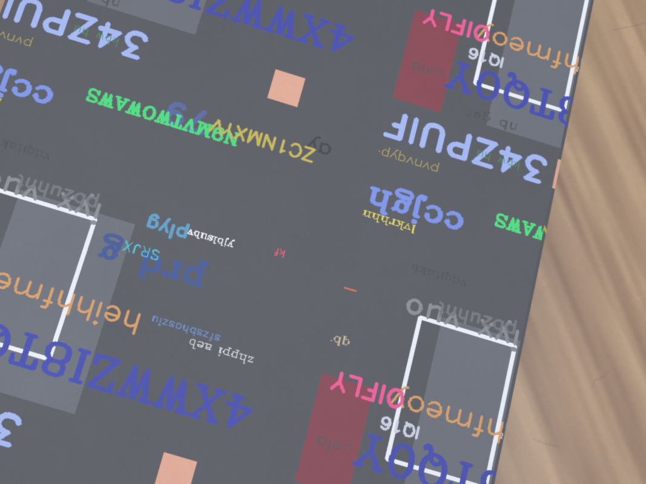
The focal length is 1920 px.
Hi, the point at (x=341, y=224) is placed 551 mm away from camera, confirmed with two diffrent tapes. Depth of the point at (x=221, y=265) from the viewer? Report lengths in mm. approximately 539 mm
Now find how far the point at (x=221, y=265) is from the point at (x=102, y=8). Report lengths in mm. approximately 88 mm
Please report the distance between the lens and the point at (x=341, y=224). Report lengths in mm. 551 mm
